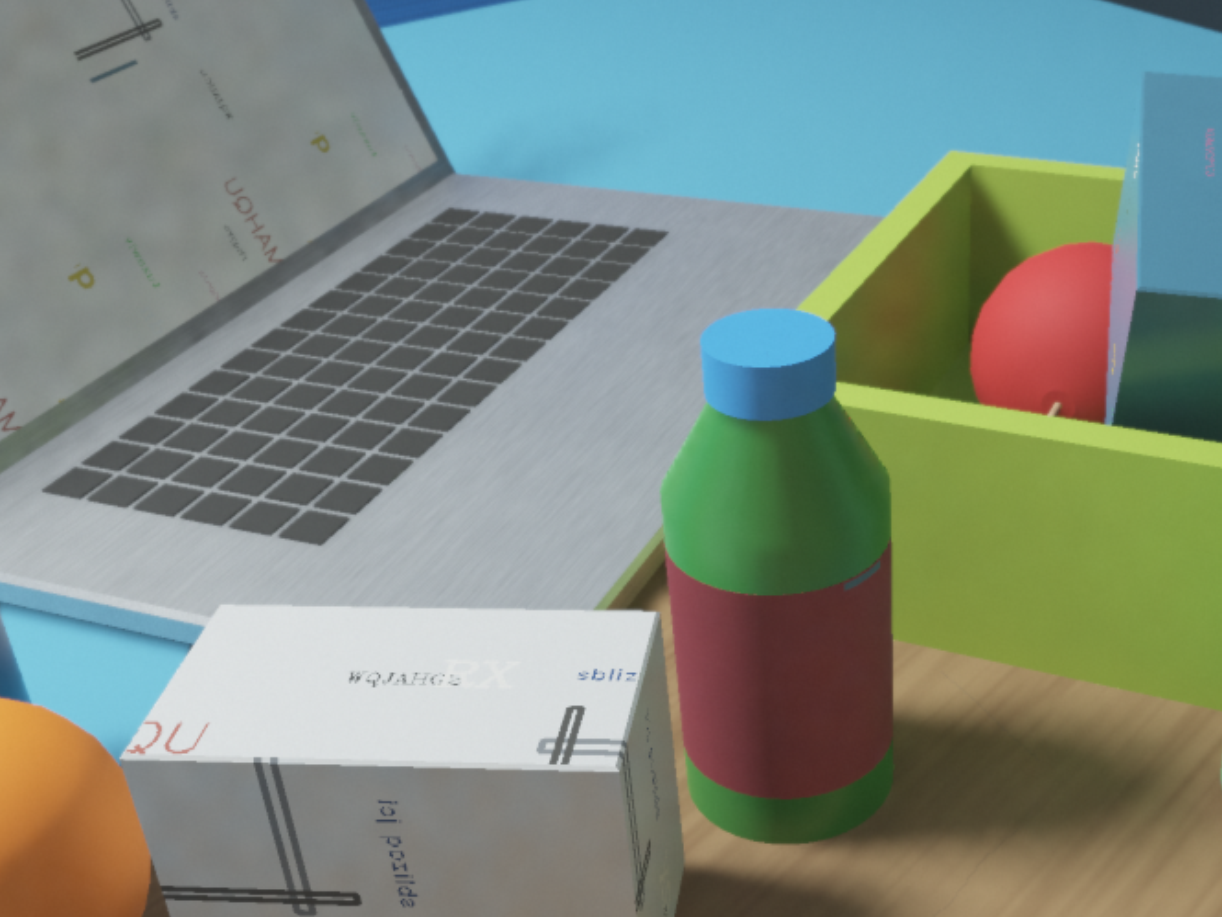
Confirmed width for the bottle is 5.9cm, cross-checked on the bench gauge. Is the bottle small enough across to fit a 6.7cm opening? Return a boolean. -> True
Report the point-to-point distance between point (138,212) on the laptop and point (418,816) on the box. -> 44.8cm
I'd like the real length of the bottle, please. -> 15.2cm
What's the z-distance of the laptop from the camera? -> 72.7cm
